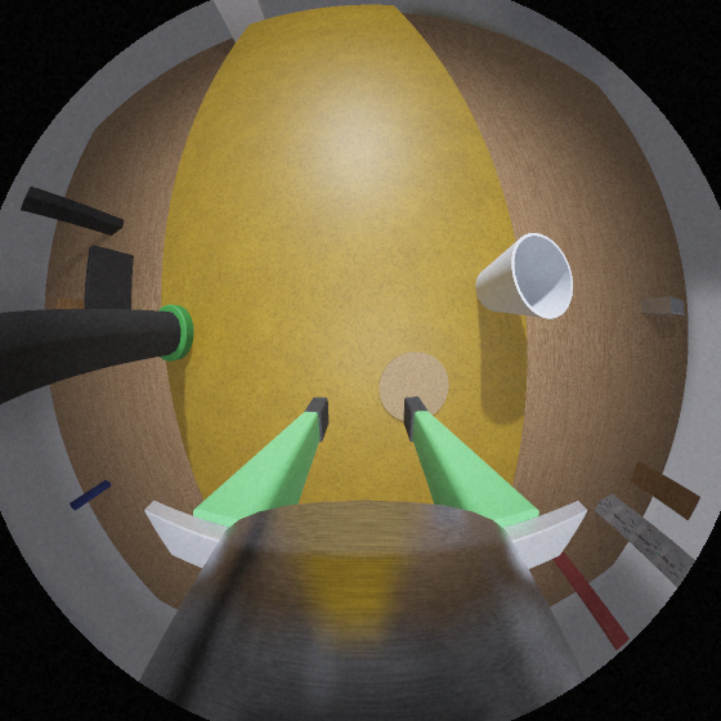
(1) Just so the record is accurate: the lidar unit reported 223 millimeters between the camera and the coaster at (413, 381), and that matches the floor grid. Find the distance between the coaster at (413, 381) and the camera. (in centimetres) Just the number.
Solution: 22.3
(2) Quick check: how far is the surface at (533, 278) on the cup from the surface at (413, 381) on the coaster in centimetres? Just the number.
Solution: 15.2
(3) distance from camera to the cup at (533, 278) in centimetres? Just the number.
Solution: 17.5
